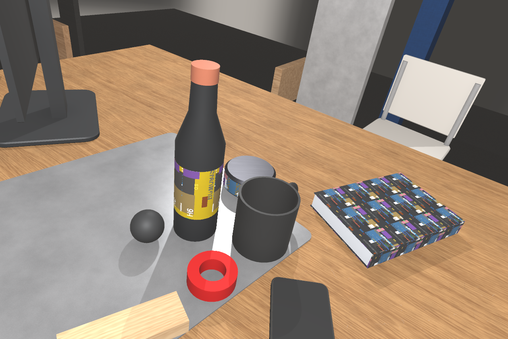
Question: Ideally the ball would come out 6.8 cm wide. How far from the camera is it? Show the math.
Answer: True span ≈ 4.2 cm
Edges: (129, 226), (164, 226)
Span in pixels = 164 - 129 = 35 px
Focal length ≈ 350 px
Distance from the camera = focal length * true span / span in pixels = 350 * 4.2 / 35 = 42.0 cm
